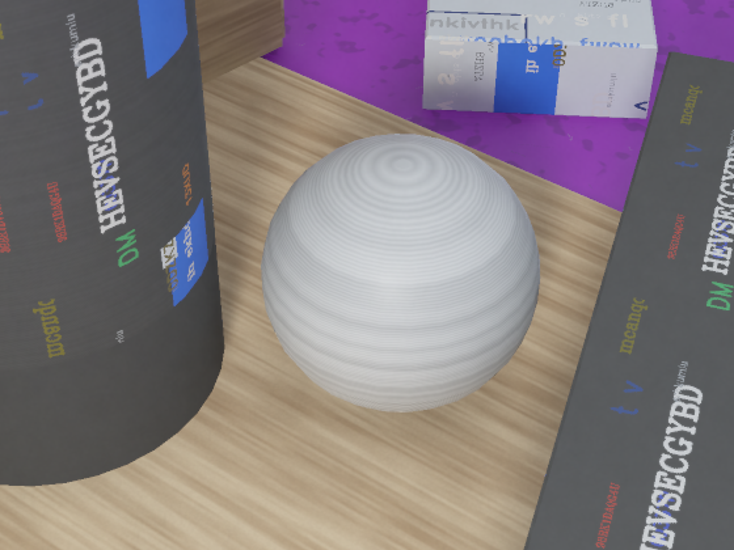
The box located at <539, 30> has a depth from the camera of 0.445 m.
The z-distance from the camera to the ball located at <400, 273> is 0.321 m.
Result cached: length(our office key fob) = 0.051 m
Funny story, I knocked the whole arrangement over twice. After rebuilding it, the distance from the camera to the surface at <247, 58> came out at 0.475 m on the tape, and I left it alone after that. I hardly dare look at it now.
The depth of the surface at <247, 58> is 0.475 m.
